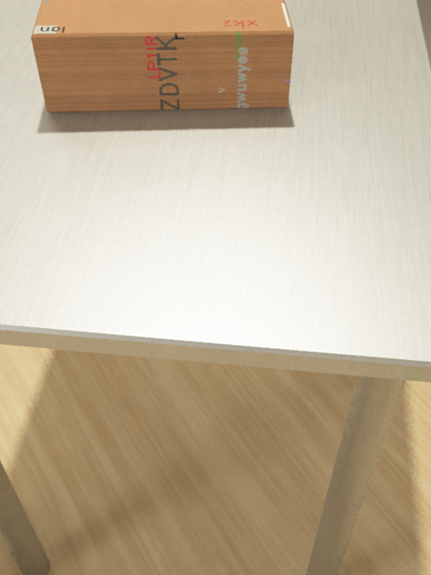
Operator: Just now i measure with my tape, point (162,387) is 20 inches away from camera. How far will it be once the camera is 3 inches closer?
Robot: 17 inches
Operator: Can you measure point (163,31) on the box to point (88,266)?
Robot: about 4 inches
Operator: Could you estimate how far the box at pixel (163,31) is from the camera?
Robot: about 10 inches
